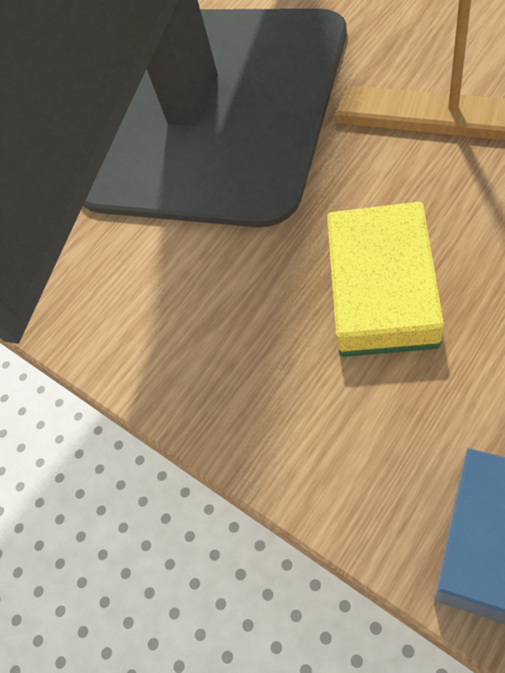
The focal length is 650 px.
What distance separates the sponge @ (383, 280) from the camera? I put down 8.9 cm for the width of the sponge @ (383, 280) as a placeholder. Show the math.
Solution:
Physical size ≈ 5.7 cm
Edge pixels: (332, 283), (434, 274)
Apparent size = sqrt((434 - 332)^2 + (283 - 274)^2) = 102 px
Depth = focal length * physical size / apparent size = 650 * 5.7 / 102 = 36.3 cm
